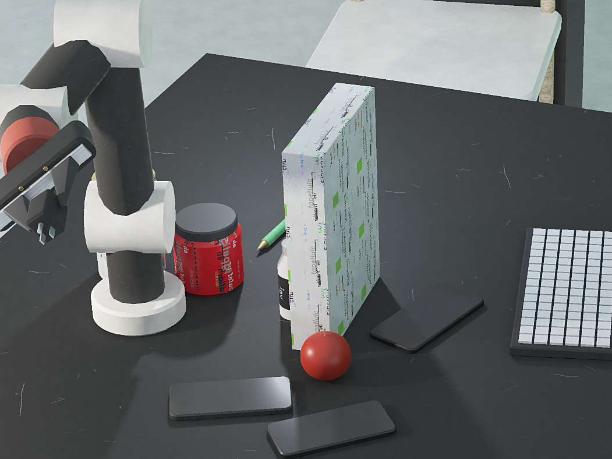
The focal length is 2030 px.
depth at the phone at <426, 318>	2.55 m
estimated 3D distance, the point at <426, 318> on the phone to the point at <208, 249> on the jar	0.29 m
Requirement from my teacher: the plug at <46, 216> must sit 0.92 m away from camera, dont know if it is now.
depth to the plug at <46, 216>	2.07 m
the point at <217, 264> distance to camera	2.61 m
